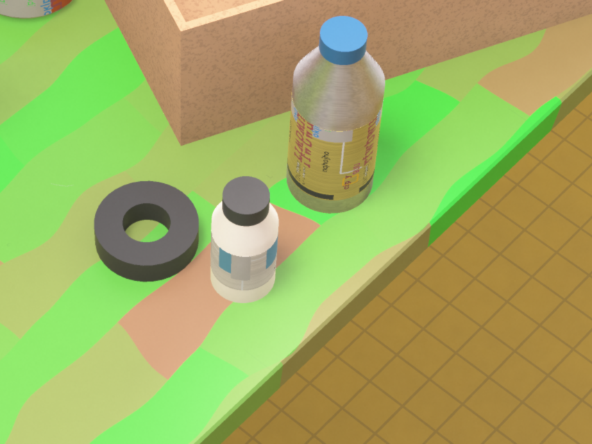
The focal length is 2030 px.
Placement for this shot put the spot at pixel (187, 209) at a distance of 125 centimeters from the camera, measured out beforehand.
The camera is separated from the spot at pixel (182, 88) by 126 centimeters.
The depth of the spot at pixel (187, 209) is 125 centimeters.
